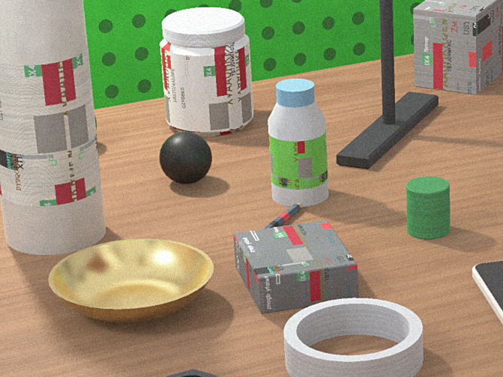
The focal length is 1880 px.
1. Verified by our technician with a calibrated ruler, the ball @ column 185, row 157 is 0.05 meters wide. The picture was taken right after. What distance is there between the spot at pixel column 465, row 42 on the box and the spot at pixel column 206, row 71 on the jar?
about 0.3 meters
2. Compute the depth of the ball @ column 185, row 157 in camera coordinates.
about 1.8 meters
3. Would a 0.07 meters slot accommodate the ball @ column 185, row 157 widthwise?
yes
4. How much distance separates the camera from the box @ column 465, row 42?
about 2.04 meters
